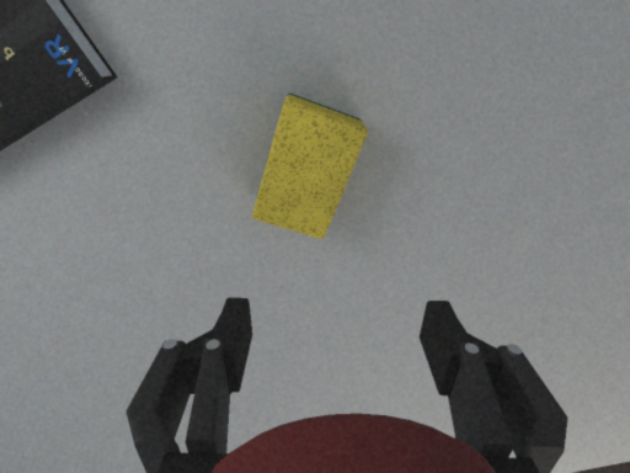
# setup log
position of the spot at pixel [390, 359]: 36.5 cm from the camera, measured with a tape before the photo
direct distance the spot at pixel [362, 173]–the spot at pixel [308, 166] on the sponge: 5.4 cm
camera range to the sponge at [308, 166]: 22.6 cm
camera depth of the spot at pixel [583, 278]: 31.3 cm
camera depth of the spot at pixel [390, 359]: 36.5 cm
